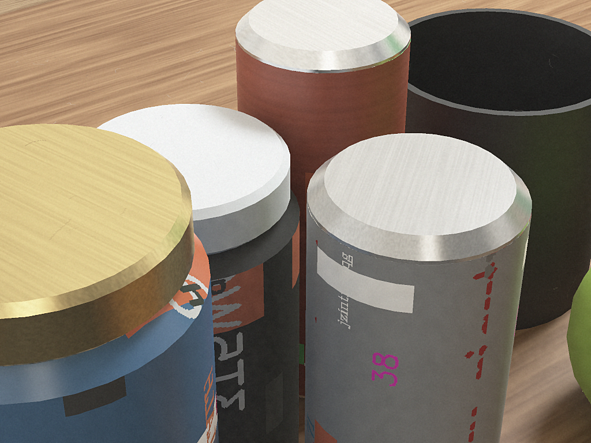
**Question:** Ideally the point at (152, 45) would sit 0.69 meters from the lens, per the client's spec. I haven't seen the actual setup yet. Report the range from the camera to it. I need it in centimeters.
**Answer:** 63.8 cm

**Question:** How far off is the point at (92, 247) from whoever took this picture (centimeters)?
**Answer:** 22.4 cm

